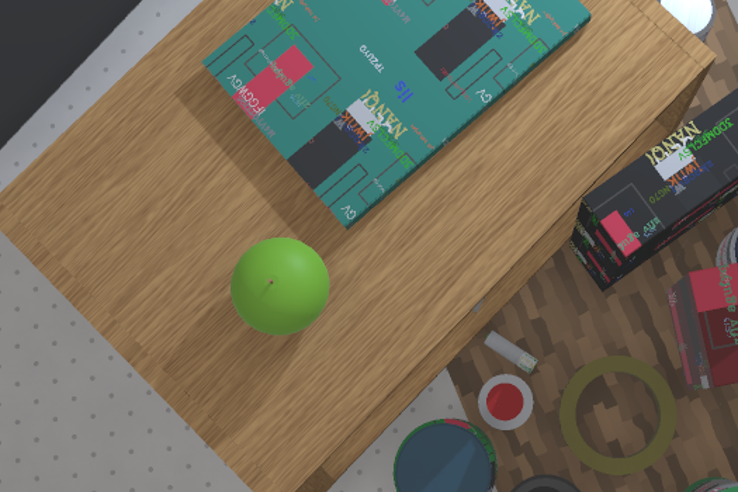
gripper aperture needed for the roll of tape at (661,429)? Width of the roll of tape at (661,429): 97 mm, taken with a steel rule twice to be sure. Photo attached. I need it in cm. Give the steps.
Real size: about 9.7 cm (as stated)
No estimate is needed, so the answer is 9.7 cm.
